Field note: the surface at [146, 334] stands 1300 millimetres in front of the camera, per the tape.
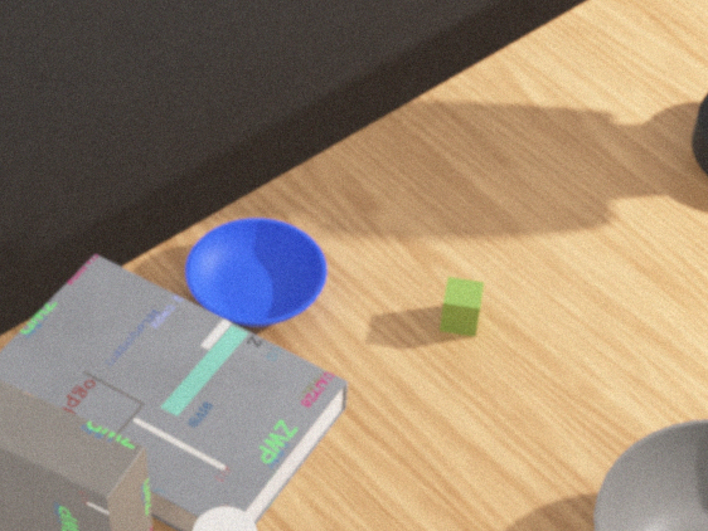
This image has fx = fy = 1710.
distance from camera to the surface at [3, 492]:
1042 millimetres.
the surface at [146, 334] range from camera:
1300 millimetres.
